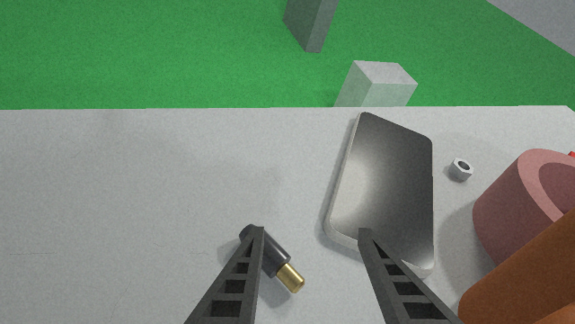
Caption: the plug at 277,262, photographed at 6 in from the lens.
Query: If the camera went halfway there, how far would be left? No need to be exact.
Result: 3 in.
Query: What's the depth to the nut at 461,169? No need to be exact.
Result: Approximately 10 in.
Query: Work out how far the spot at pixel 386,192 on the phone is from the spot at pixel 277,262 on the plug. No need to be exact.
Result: Approximately 4 in.
